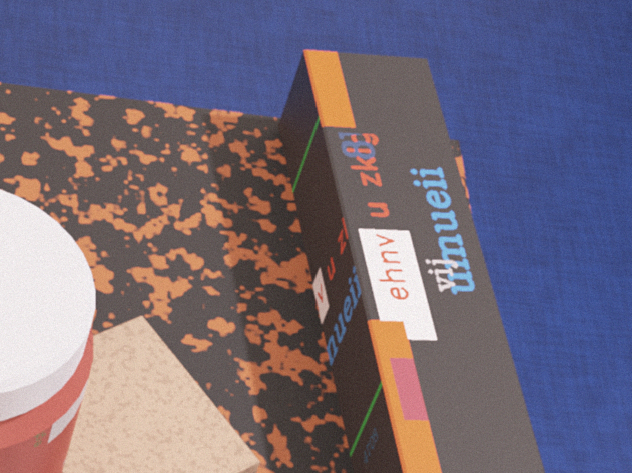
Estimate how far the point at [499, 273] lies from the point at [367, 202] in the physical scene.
1087 mm.
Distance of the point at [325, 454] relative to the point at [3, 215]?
178 mm.
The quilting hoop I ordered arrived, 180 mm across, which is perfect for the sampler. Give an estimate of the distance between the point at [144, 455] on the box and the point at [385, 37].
1338 mm.
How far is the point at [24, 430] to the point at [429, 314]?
189 mm.
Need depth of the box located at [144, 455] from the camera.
621 mm.
